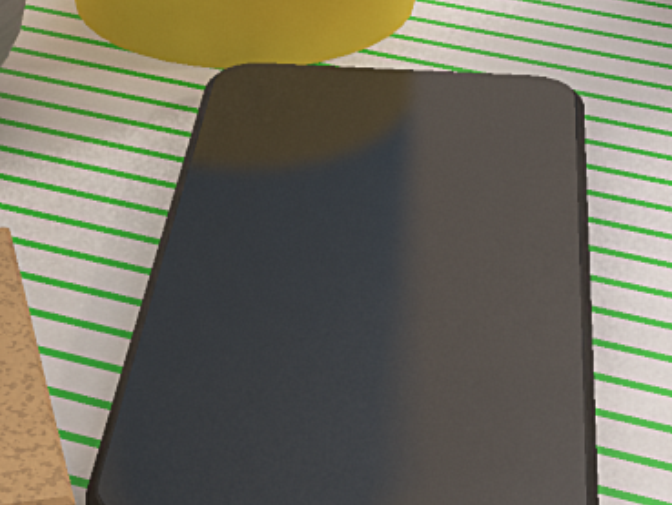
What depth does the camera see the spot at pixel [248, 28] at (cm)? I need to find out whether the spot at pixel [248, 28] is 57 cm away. 46
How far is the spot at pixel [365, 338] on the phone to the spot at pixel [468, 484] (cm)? 4.2
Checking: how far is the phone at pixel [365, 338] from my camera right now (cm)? 35.9
